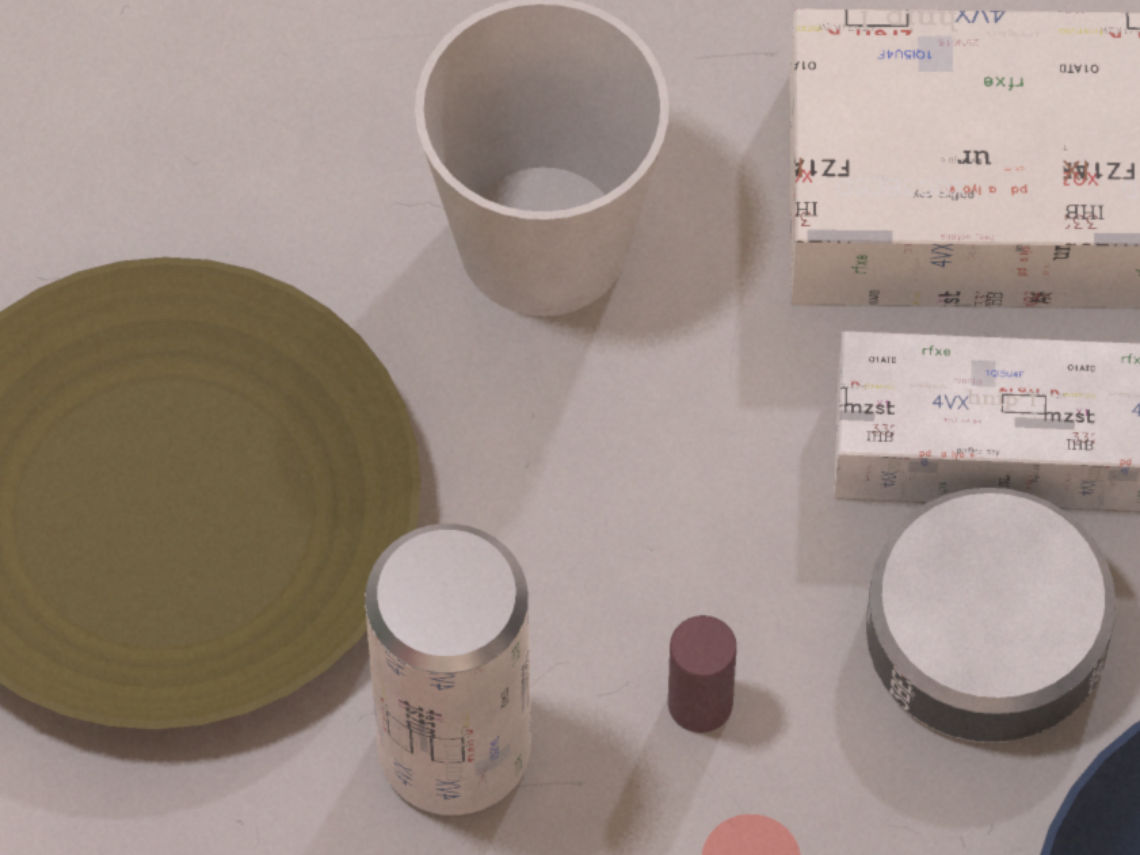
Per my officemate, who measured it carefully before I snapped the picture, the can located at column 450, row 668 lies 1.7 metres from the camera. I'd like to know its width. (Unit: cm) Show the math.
Depth = 170.0 cm, as given
Edges: (372, 671), (529, 667)
Apparent span = sqrt((529 - 372)^2 + (671 - 667)^2) = 157 px
Focal length ≈ 5600 px
Real span = depth * apparent span / focal length = 170.0 * 157 / 5600 = 4.8 cm
